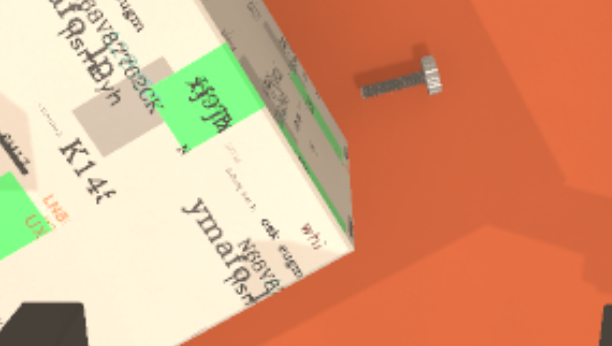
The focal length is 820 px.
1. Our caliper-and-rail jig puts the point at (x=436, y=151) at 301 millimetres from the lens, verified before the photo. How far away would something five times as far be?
1505 millimetres
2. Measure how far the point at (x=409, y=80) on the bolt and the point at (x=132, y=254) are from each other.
125 millimetres
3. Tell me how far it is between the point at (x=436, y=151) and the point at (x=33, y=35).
159 millimetres
